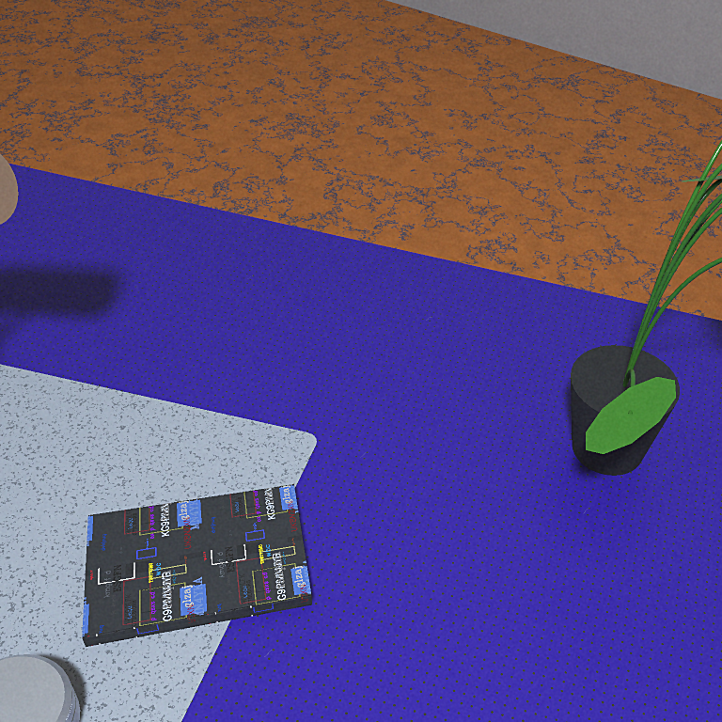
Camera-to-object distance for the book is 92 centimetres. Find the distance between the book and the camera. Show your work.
Distance: about 92.0 cm (given)
There's nothing to calculate: the depth is 92.0 cm.
